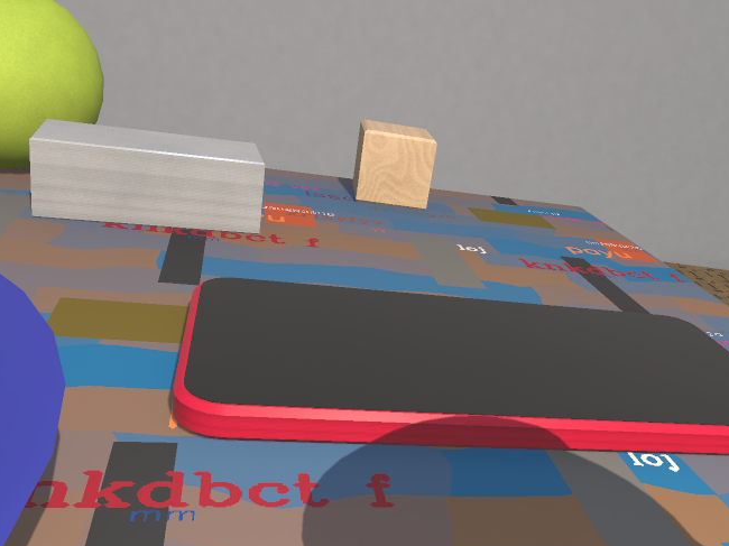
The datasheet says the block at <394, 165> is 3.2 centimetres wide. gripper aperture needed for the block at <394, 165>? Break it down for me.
True size ≈ 3.2 cm (given)
There's nothing to calculate: the width is 3.2 cm.
